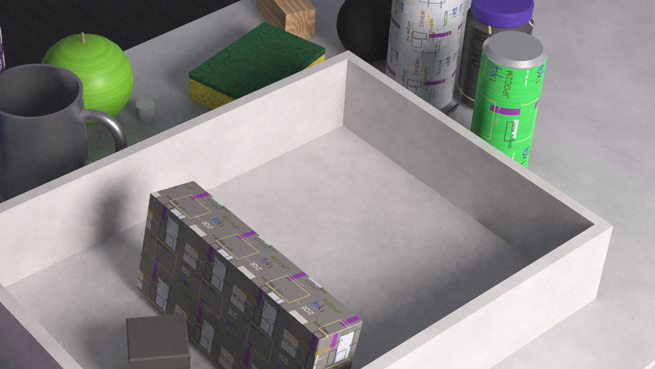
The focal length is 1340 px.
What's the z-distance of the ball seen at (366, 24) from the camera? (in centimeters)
The depth is 125.5 centimetres.
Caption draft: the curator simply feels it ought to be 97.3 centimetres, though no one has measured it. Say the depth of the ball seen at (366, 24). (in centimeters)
Its depth is about 125.5 centimetres.
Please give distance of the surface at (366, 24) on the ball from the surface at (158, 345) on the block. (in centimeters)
Estimated: 44.5 centimetres.
